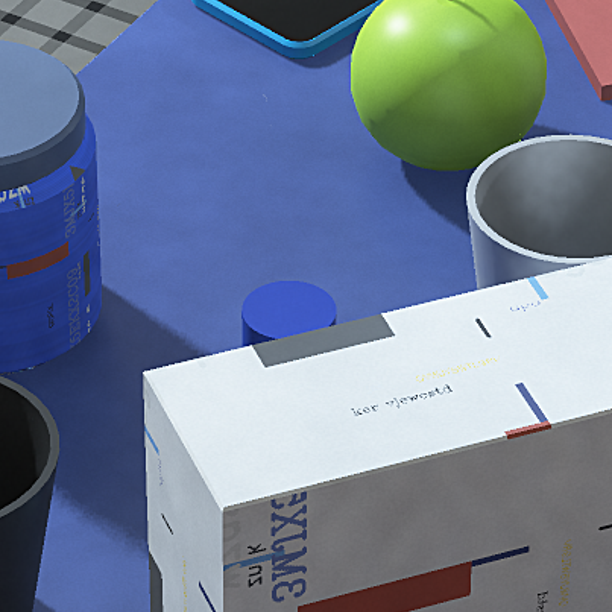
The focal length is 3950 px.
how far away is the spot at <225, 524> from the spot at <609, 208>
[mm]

About 477 mm, straight-line.

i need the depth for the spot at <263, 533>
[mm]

977 mm, roughly.

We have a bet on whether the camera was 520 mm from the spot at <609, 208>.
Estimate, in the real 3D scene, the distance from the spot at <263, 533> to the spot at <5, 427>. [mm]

363 mm

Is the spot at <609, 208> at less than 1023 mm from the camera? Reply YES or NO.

NO.

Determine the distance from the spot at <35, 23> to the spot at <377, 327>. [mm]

Roughly 1839 mm.

